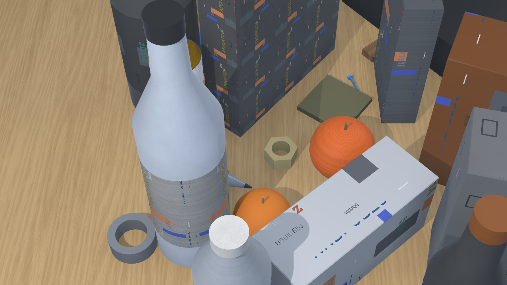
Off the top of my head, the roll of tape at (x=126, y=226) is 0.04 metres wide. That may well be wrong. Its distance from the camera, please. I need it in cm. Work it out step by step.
Real size ~ 4.6 cm
Opposite edges: (109, 244), (155, 232)
Apparent size = sqrt((155 - 109)**2 + (244 - 232)**2) = 48 px
Focal length ~ 730 px
Depth = focal length * real size / apparent size = 730 * 4.6 / 48 = 70.0 cm
